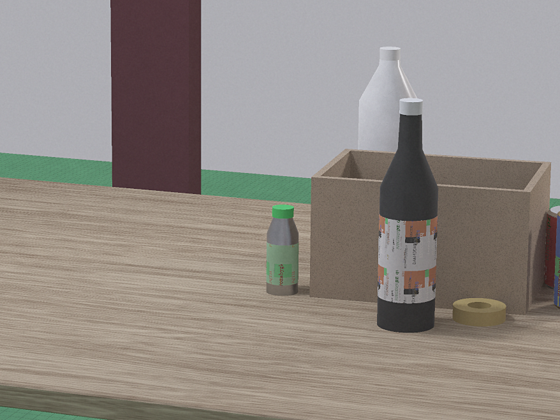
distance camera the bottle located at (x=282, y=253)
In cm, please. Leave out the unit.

283

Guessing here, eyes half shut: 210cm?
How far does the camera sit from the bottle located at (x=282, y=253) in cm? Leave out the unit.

283

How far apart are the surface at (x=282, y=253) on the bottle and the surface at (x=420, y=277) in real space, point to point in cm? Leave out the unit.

24

